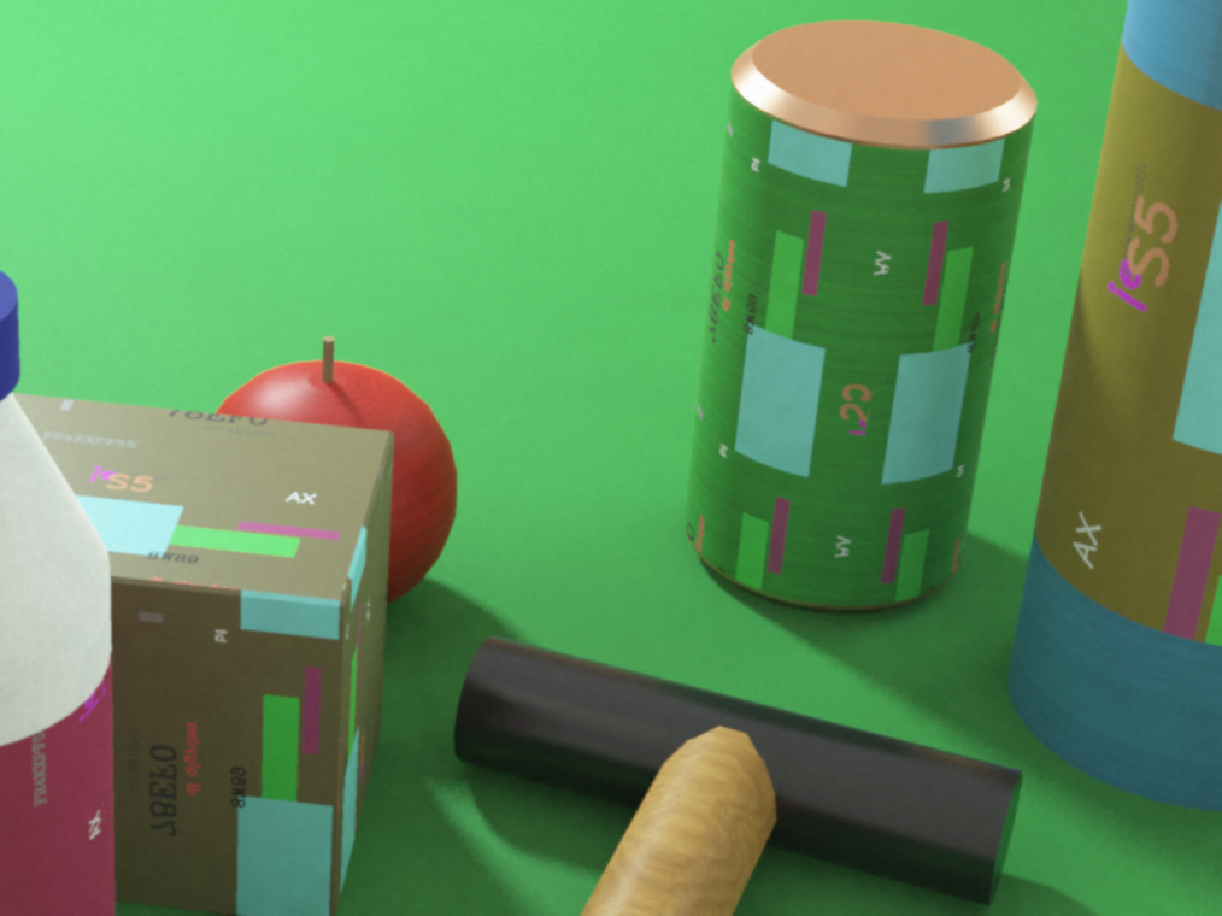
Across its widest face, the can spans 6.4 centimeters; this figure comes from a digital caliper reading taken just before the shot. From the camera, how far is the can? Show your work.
Actual span ≈ 6.4 cm (as stated)
Edge pixels: (708, 294), (997, 340)
Span in pixels = sqrt((997 - 708)^2 + (340 - 294)^2) = 293 px
Focal length ≈ 2670 px
Depth = focal length * actual span / span in pixels = 2670 * 6.4 / 293 = 58.3 cm
